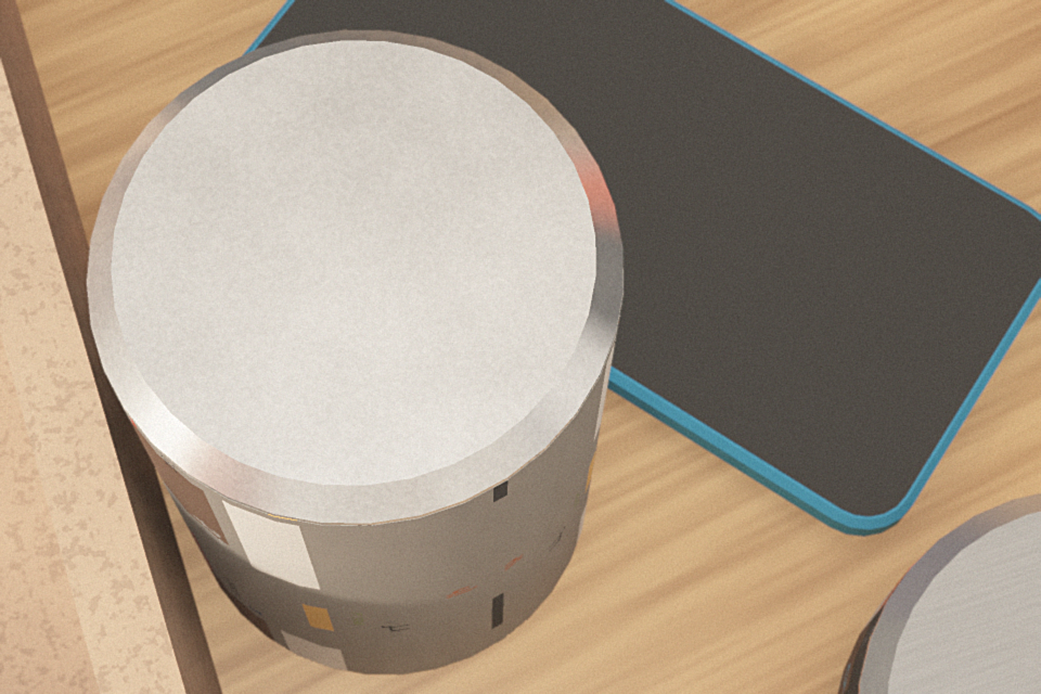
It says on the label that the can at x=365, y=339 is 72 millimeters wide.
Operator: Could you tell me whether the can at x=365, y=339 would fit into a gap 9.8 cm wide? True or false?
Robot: True
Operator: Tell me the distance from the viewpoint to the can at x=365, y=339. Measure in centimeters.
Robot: 26 cm
